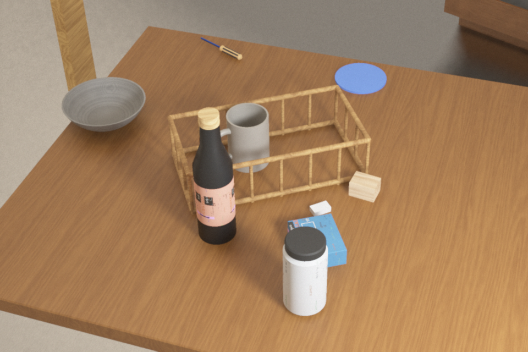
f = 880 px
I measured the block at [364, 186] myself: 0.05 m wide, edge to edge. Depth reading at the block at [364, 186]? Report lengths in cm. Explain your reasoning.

Actual size = 5.0 cm (given)
Endpoints: (349, 182), (379, 190)
Apparent size = sqrt((379 - 349)^2 + (190 - 182)^2) = 31 px
Depth = focal length * actual size / apparent size = 880 * 5.0 / 31 = 141.9 cm
